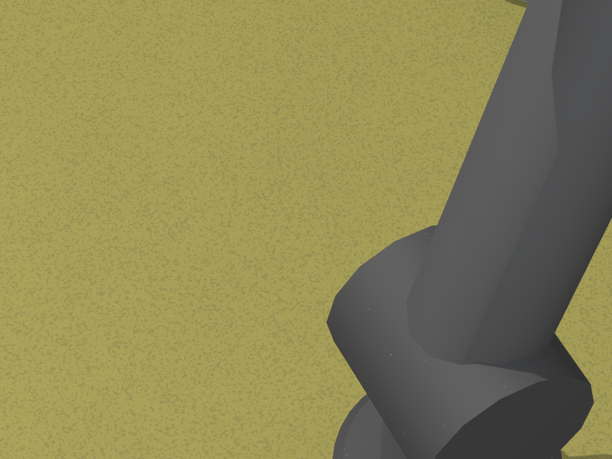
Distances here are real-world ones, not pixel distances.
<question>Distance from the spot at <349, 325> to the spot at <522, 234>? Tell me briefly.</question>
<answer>Estimated: 9.7 cm.</answer>
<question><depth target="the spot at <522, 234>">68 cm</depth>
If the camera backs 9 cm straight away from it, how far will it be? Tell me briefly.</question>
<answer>That would be 77 cm.</answer>
